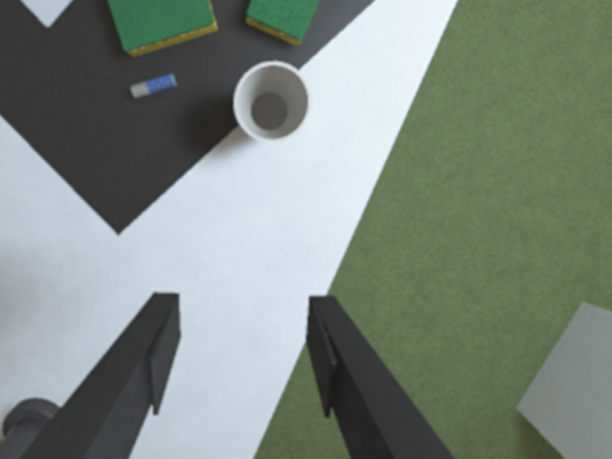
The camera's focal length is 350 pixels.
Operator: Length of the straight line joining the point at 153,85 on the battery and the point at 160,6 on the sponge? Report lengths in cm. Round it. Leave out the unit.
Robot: 8
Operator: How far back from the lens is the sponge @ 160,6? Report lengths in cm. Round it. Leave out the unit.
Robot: 34
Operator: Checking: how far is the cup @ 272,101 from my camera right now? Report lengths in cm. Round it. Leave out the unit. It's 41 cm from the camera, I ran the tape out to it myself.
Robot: 41
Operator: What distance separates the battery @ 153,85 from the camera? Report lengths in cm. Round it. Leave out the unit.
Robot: 37
